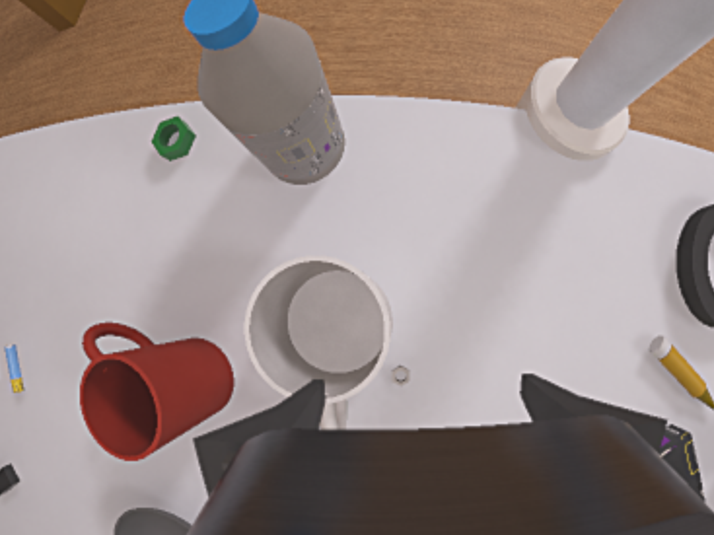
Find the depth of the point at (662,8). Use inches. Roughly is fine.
Depth: 5 inches.
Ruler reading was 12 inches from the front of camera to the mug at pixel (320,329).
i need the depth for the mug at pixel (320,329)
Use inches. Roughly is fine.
The camera is 12 inches from the mug at pixel (320,329).
